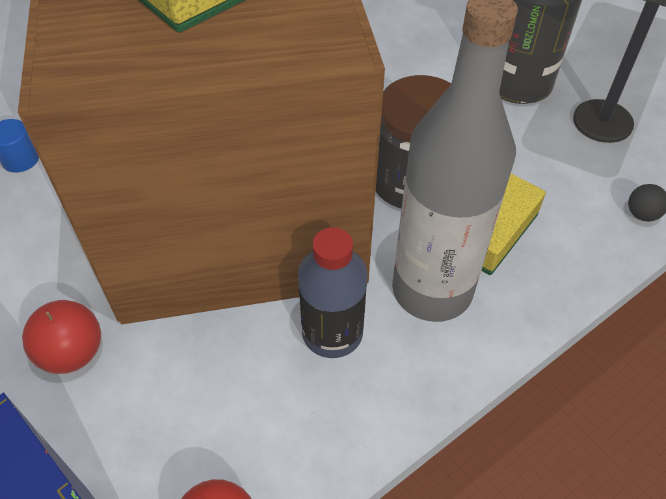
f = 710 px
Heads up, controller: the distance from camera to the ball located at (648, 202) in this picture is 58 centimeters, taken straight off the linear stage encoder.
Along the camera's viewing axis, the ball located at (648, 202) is 58 centimeters out.
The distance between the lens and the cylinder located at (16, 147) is 61.2 centimeters.
